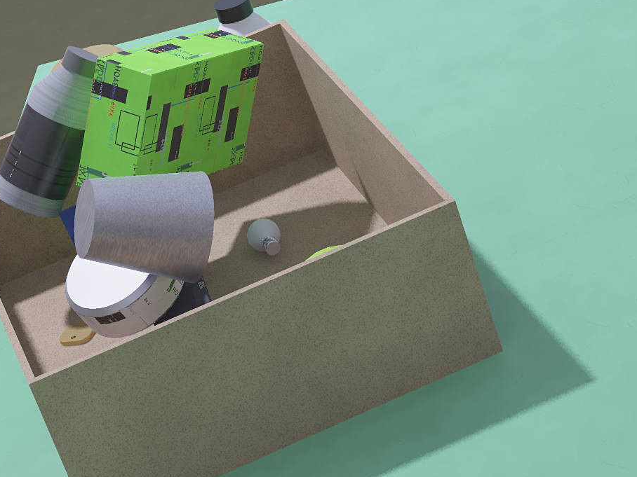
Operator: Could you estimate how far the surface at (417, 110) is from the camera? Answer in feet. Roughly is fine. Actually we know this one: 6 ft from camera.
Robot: 6
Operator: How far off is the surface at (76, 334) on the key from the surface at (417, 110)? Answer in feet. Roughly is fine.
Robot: 1
